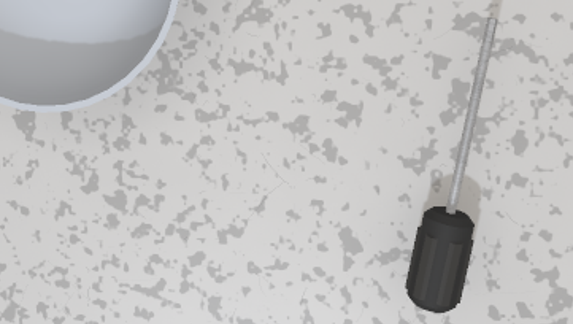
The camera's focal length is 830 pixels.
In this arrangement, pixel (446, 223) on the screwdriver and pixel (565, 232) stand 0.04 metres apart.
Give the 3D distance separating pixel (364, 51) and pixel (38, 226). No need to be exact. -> 0.13 metres.
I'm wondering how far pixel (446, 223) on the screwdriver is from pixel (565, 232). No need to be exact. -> 0.04 metres.
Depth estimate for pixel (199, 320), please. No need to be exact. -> 0.29 metres.
